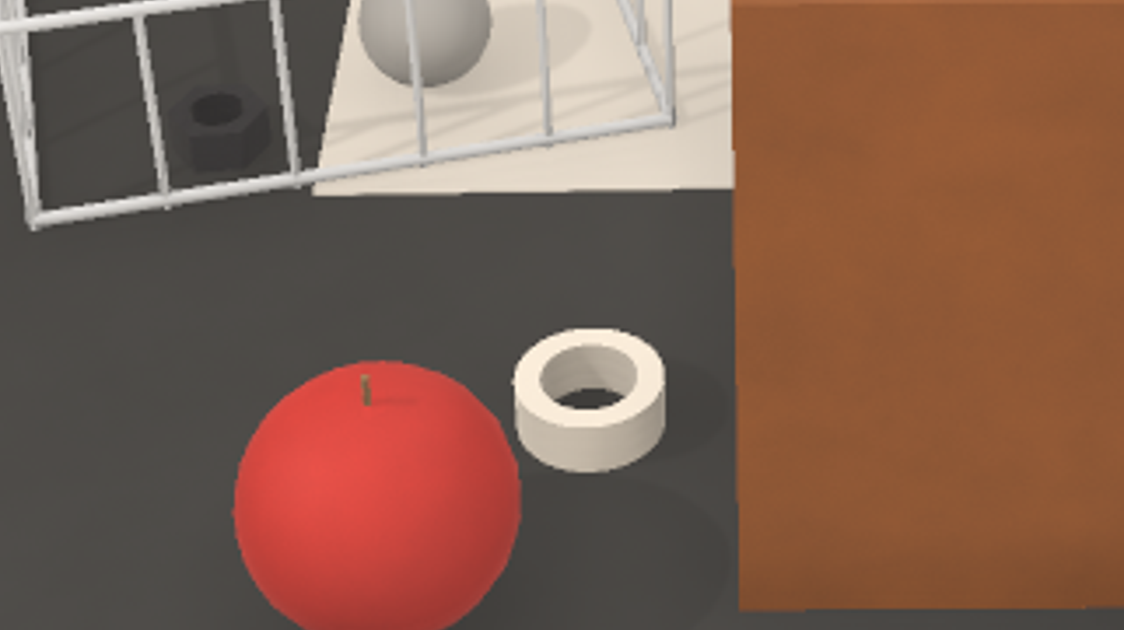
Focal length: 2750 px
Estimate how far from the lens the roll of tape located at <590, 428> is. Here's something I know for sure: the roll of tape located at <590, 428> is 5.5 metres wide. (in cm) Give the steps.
5.5 metres can't be right, so I'll go by the picture.
Actual size ≈ 4.7 cm
Opposite edges: (516, 400), (663, 400)
Size in the image = 663 - 516 = 147 px
Distance from the camera = focal length × actual size / size in the image = 2750 × 4.7 / 147 = 87.9 cm
